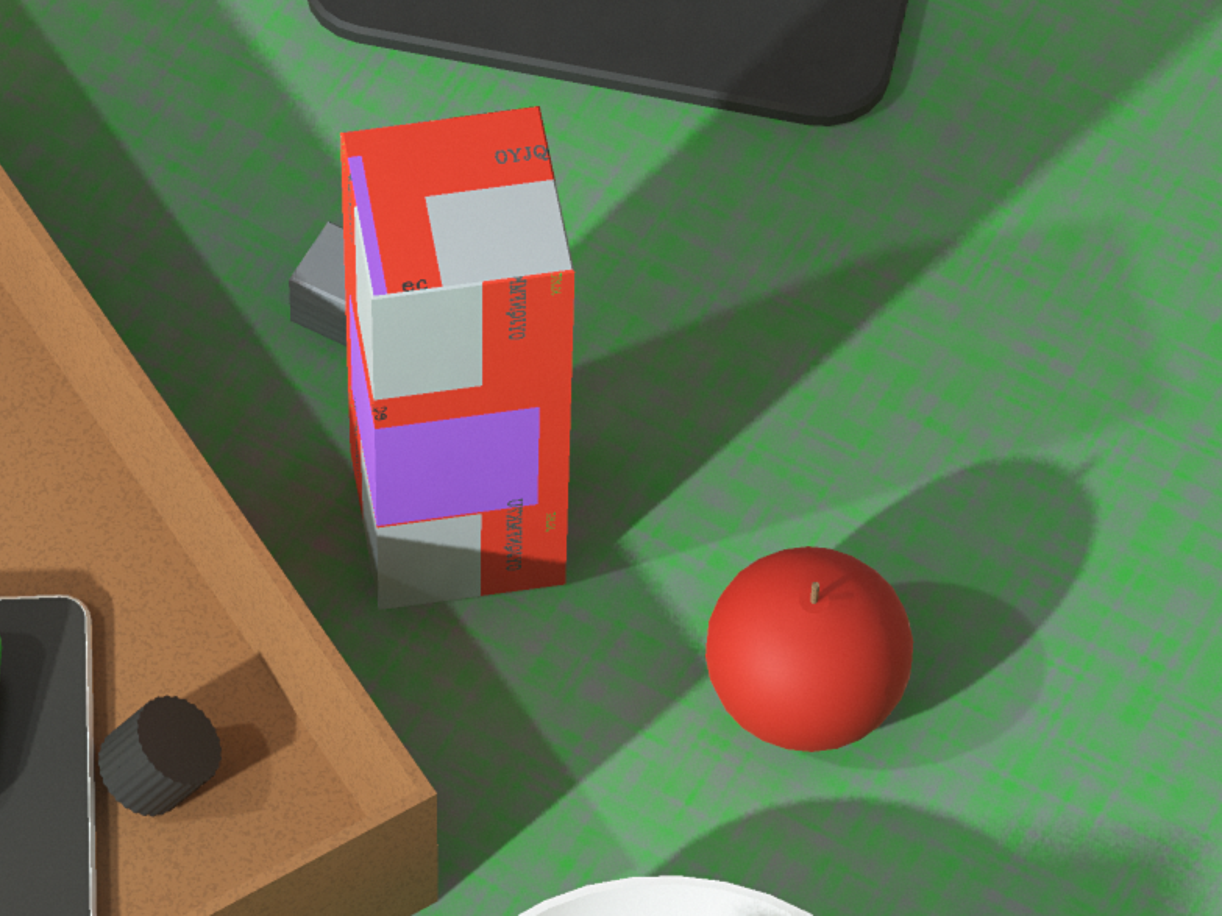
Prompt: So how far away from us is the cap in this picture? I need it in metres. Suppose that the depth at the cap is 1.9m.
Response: 1.9m

